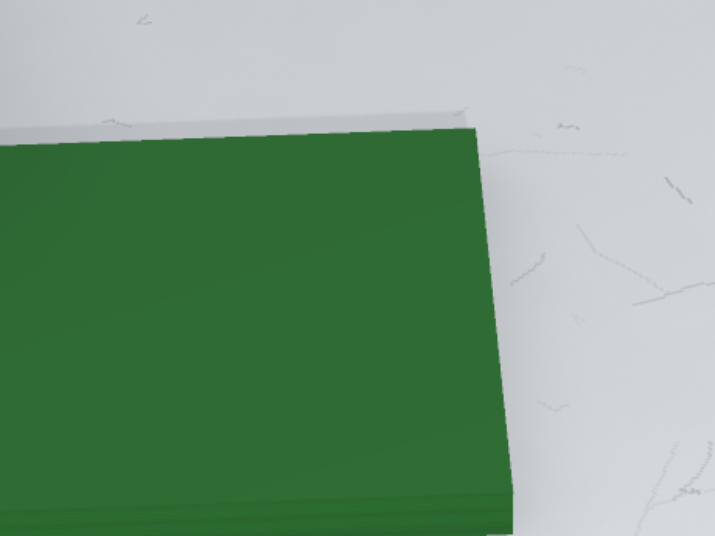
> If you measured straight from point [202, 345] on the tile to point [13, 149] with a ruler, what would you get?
0.064 m.
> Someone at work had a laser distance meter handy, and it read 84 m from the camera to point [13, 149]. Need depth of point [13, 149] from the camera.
About 0.626 m, going by the photo. Is 84 m a typo?
